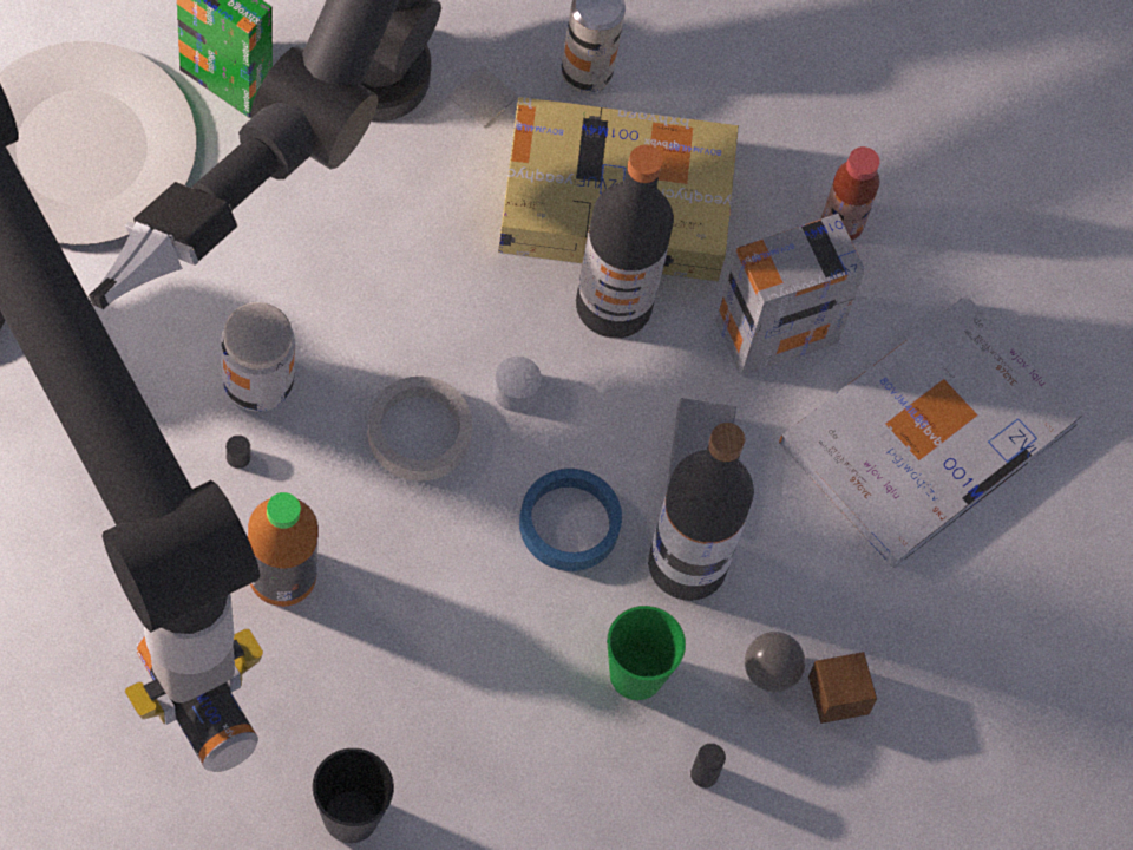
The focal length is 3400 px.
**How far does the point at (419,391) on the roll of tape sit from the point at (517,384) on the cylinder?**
10cm.

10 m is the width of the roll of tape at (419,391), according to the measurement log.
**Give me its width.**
About 10cm, going by the photo. Is 10 m a typo?

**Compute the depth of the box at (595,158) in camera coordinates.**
333cm.

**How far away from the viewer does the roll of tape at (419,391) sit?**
327cm.

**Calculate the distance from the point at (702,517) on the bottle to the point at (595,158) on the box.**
46cm.

